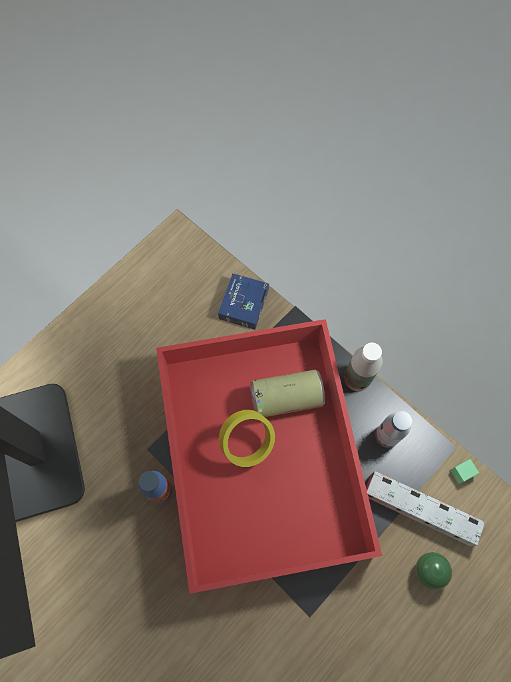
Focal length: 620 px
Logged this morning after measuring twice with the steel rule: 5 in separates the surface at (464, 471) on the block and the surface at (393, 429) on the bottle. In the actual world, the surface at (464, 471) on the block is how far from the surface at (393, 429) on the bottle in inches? 5 in
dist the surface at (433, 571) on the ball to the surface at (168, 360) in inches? 18 in
